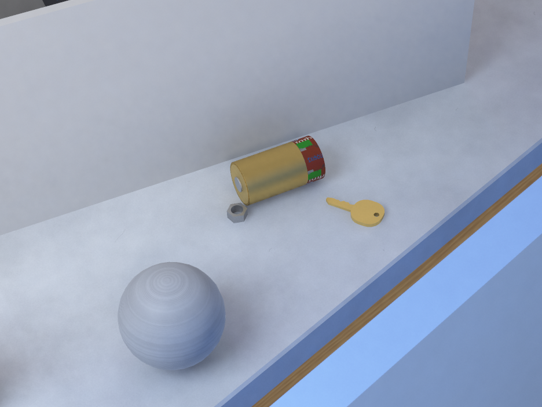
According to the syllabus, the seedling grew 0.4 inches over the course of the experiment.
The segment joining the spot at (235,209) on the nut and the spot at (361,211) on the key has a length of 3.5 inches.
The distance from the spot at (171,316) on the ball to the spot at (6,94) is 7.2 inches.
